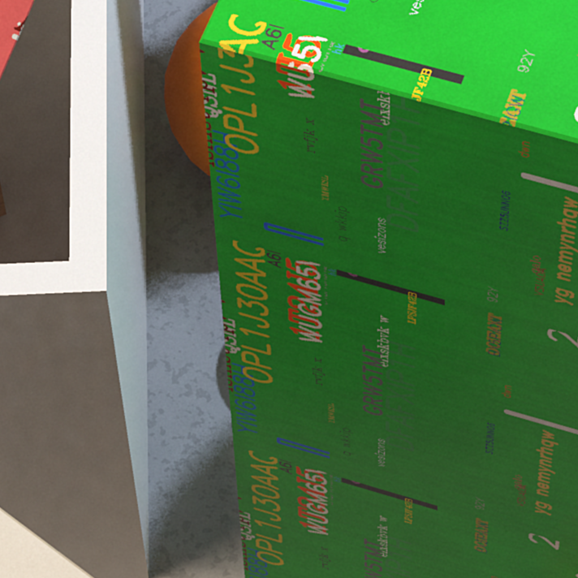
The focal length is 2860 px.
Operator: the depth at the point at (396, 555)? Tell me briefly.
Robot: Maybe 0.86 m.
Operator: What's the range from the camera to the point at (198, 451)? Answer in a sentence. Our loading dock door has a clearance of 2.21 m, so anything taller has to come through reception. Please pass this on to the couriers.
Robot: It's 0.94 m away.
